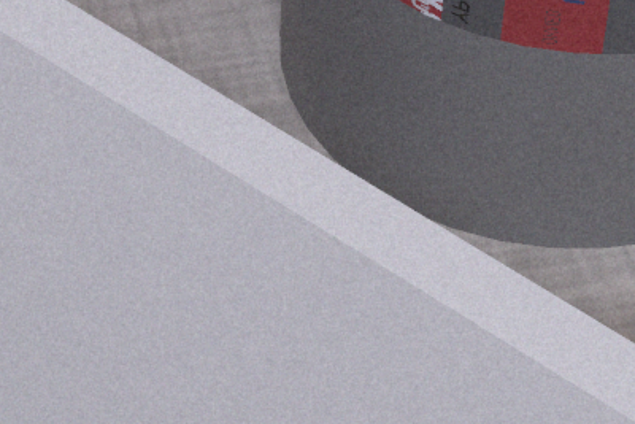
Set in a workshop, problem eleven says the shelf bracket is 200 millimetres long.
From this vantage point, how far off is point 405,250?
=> ~264 millimetres
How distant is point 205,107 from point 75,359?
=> ~37 millimetres
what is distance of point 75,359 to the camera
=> ~301 millimetres
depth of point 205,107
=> ~274 millimetres
